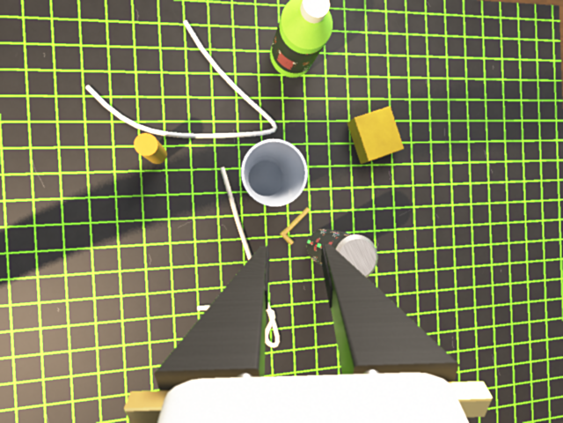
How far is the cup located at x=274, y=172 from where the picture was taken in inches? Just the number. 20.2
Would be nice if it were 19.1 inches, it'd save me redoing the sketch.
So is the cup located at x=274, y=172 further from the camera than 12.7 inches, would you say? Yes.
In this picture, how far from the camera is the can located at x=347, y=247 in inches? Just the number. 15.6
